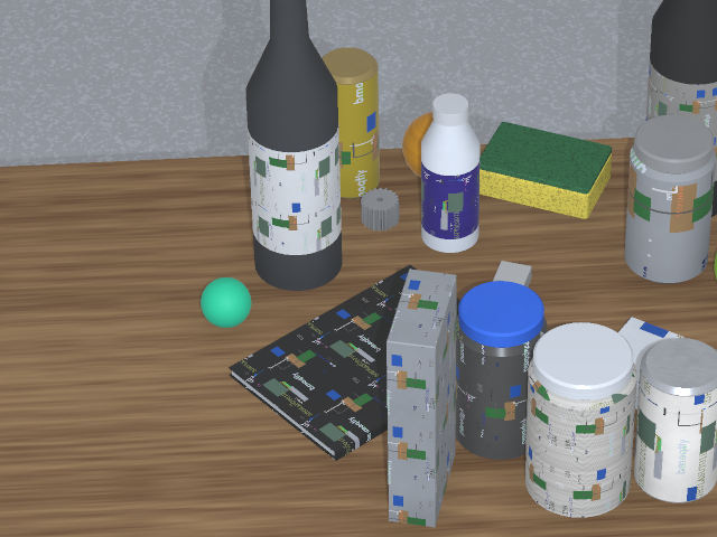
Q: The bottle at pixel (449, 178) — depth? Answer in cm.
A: 243cm
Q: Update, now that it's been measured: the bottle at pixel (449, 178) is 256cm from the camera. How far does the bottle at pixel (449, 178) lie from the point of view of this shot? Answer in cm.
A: 256cm
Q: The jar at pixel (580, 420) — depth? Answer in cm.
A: 227cm
